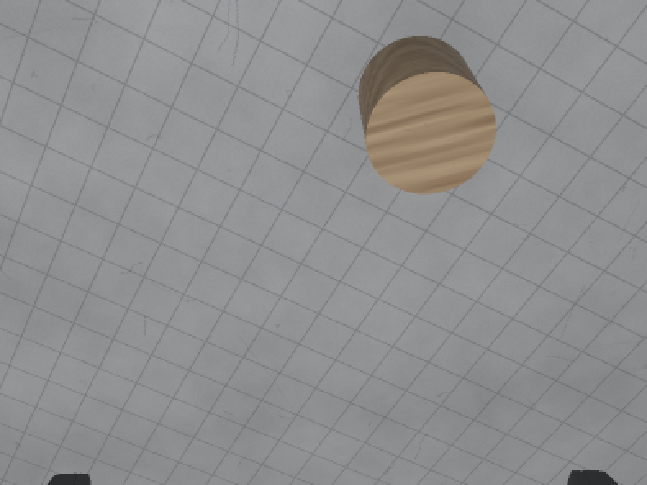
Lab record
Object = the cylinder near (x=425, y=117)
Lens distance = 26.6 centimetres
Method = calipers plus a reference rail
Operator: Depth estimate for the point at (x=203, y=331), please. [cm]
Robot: 36.3
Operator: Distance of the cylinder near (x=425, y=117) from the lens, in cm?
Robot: 26.6
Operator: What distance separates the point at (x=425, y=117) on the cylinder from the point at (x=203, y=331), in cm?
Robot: 15.8
